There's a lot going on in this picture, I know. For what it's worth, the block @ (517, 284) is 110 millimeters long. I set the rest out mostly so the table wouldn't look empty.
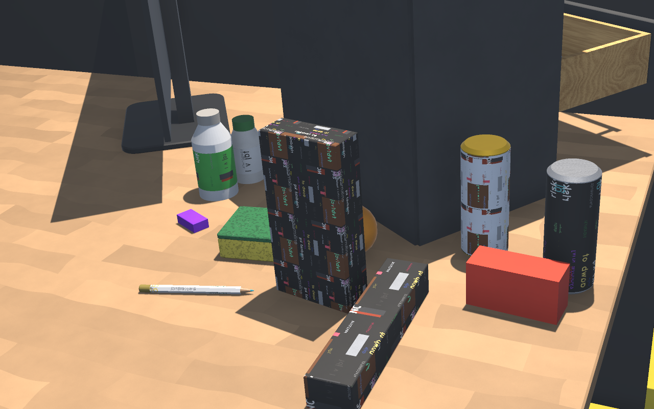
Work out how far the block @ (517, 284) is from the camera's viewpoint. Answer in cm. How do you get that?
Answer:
Actual span = 11.0 cm (your figure)
Edges: (466, 274), (568, 295)
Span in pixels = sqrt((568 - 466)^2 + (295 - 274)^2) = 104 px
Focal length ≈ 860 px
Distance = focal length * actual span / span in pixels = 860 * 11.0 / 104 = 91.0 cm
